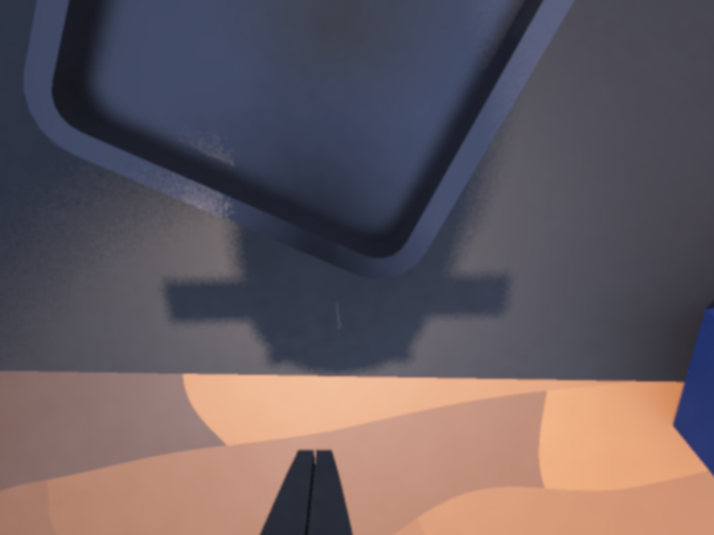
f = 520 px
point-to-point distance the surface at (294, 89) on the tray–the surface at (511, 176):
2.2 inches
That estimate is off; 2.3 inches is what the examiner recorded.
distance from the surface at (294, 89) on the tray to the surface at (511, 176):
2.3 inches
